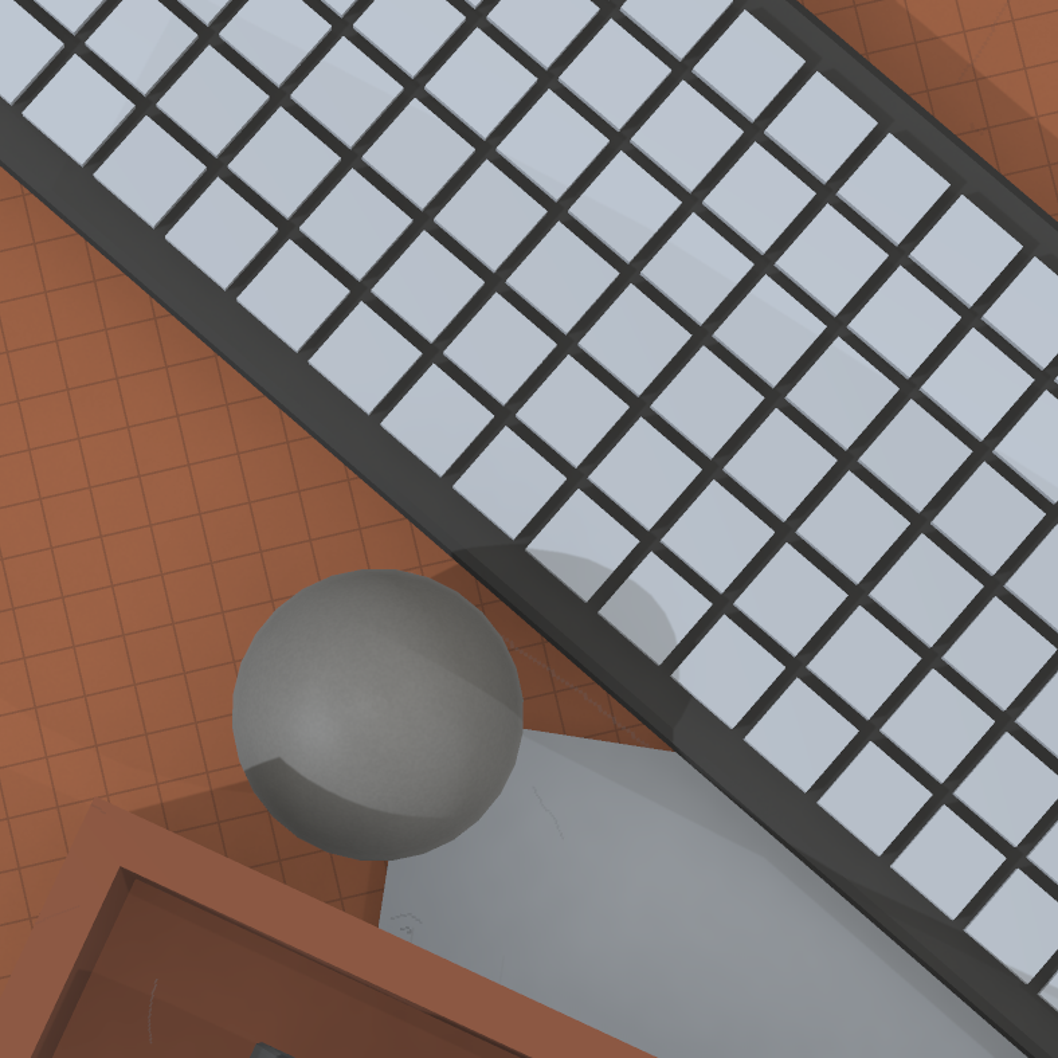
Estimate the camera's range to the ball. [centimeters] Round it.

Approximately 86 cm.

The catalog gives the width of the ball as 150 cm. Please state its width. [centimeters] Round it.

I think there's been a mix-up: it looks like 6 cm, not 150 cm.

